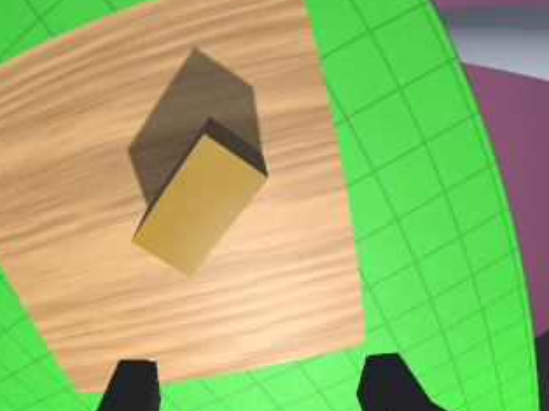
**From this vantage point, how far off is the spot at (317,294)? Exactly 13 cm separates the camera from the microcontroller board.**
~31.8 cm.

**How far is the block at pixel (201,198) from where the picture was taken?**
~22.7 cm.

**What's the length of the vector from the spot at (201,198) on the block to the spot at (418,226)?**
~16.8 cm.

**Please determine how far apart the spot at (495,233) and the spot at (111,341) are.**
~33.2 cm.

